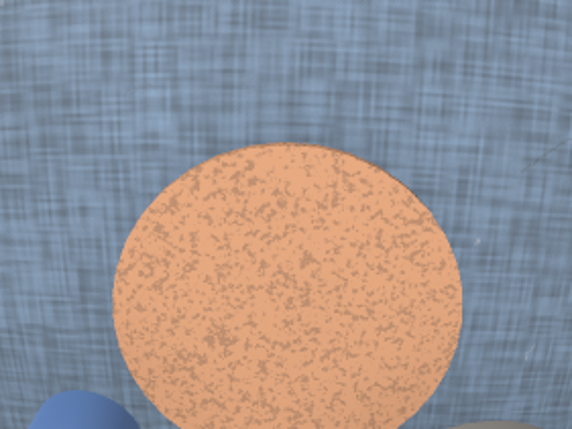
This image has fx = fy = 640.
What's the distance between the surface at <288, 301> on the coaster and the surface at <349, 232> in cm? 2.4 cm.
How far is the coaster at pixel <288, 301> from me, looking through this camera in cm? 16.2 cm.
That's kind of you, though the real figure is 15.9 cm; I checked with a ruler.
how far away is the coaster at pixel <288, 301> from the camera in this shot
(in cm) 15.9 cm.
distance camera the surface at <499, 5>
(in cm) 14.1 cm.
